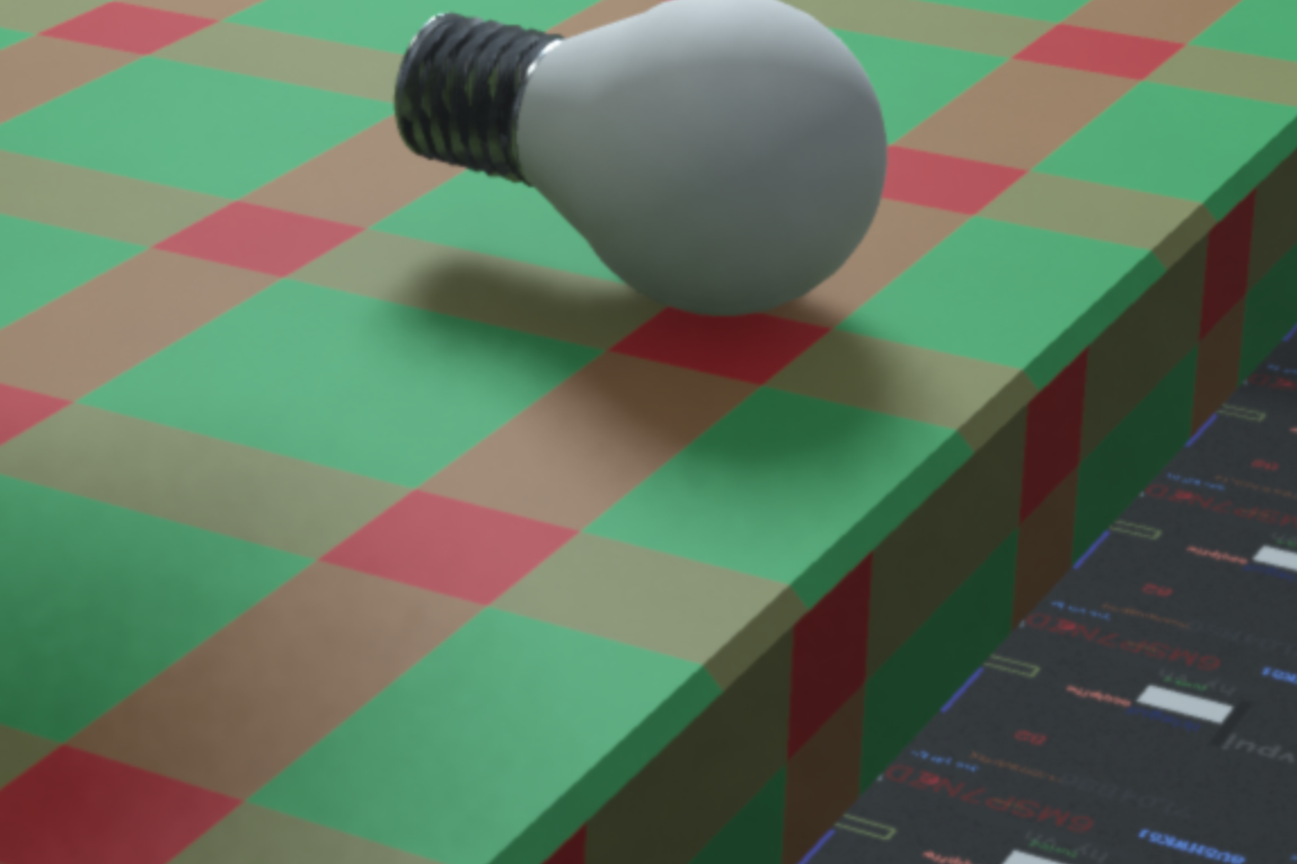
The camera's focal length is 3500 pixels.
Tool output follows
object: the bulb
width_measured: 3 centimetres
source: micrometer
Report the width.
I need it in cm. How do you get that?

Actual size: about 3.0 cm (given)
So the width is 3.0 cm.
